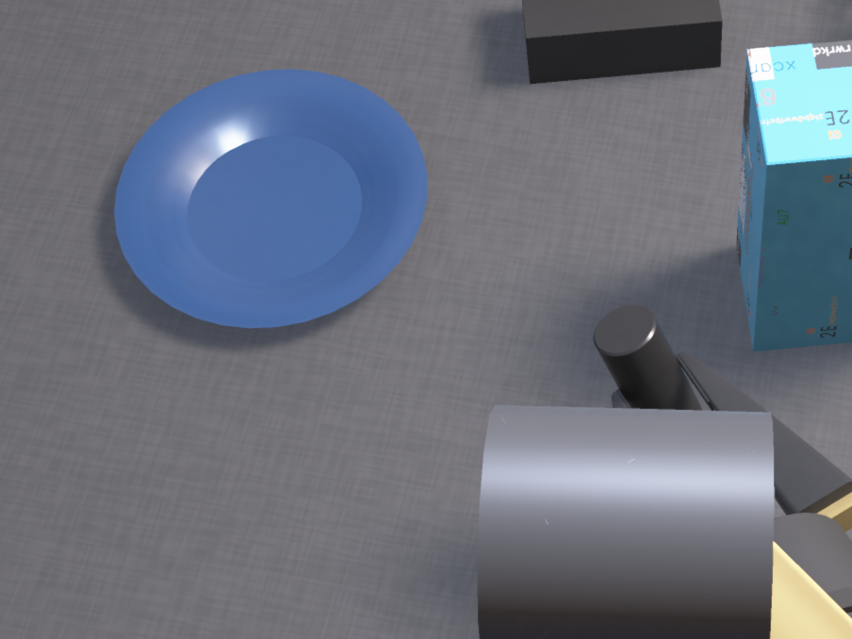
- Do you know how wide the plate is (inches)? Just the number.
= 6.5
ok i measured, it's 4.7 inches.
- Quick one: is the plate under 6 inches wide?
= Yes
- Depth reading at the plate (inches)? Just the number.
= 32.6
